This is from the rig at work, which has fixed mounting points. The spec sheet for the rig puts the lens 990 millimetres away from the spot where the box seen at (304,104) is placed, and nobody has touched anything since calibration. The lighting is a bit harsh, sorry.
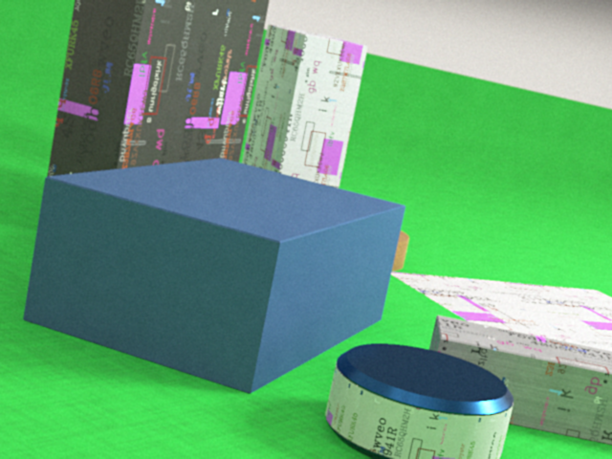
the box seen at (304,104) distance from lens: 990 millimetres
